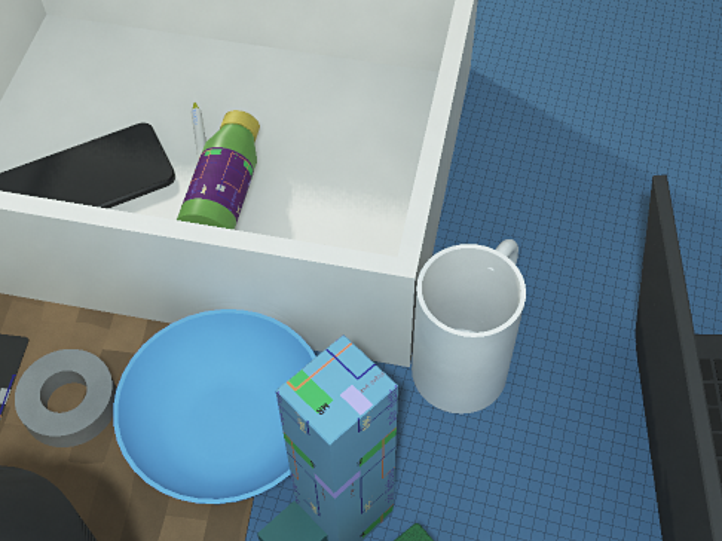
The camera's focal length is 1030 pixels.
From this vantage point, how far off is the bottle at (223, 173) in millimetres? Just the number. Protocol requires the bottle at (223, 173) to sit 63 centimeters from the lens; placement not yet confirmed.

779

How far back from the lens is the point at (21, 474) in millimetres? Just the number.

442

